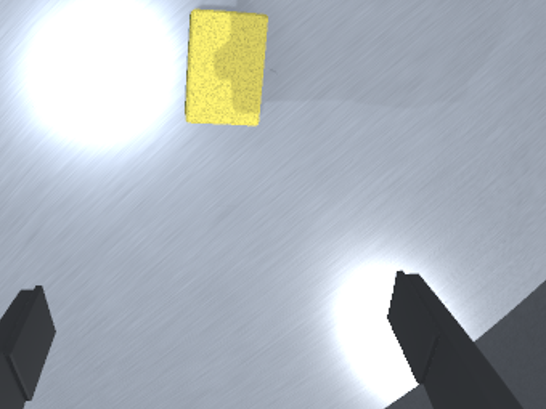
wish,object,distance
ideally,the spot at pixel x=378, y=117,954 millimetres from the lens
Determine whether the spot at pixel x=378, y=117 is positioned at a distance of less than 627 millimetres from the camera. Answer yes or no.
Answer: Yes
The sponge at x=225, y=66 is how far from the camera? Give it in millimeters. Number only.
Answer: 350
